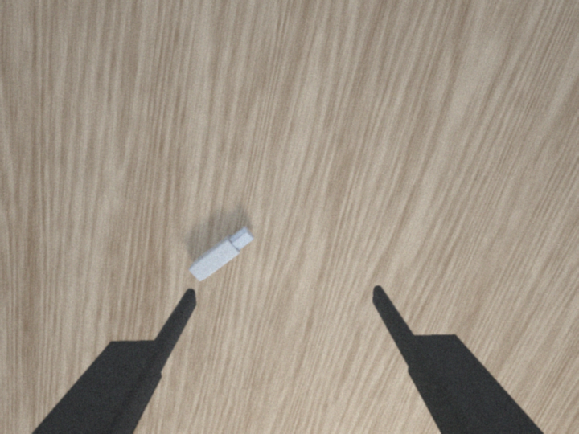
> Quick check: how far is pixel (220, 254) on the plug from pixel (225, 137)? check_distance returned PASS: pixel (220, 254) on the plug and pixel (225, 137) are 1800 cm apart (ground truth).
It looks closer to 8.9 cm, so I'd double-check that 1800 cm.
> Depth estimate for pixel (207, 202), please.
22.5 cm.
